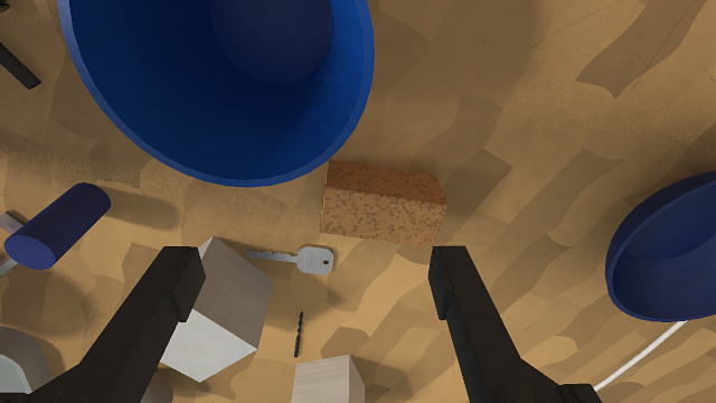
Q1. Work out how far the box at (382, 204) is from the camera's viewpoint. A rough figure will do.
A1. The box at (382, 204) sits about 7 in away.

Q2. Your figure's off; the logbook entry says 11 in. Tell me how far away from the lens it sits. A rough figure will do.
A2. That's 11 in.

